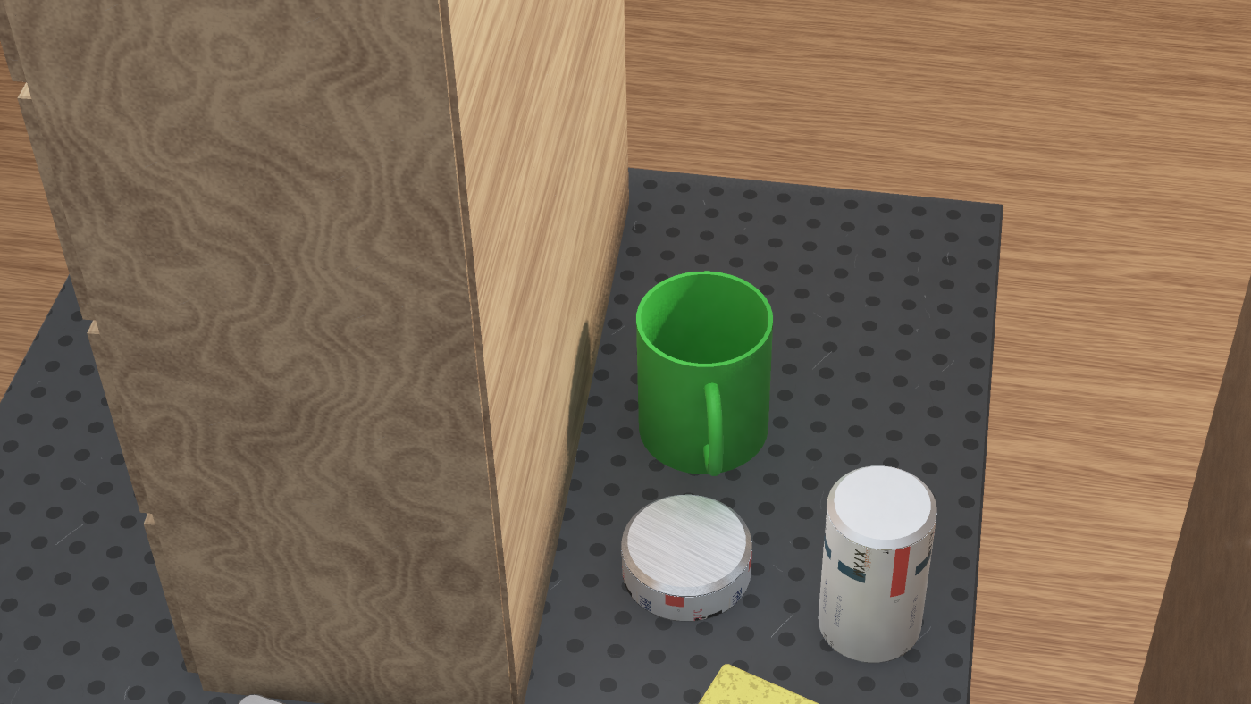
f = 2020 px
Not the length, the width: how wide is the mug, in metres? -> About 0.09 metres across.
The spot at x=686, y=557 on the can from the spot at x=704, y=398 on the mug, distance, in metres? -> Estimated: 0.11 metres.
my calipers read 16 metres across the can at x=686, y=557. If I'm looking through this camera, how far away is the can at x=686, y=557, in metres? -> Around 1.3 metres.
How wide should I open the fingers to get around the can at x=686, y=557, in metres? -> Roughly 0.08 metres. The 16 metres figure must have the wrong number or unit.
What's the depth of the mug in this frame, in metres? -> Roughly 1.34 metres.
